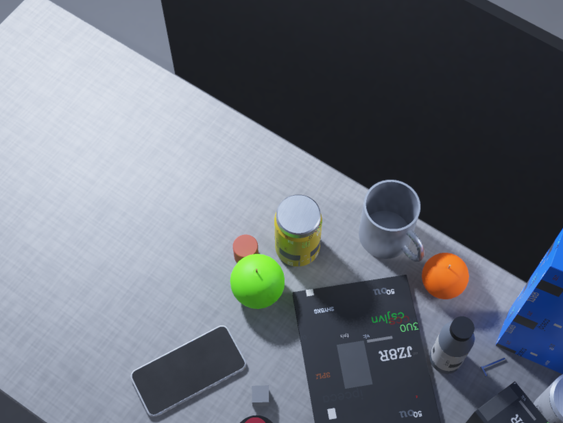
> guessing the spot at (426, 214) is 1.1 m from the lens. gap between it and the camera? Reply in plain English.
The z-distance from the camera to the spot at (426, 214) is 2.06 m.
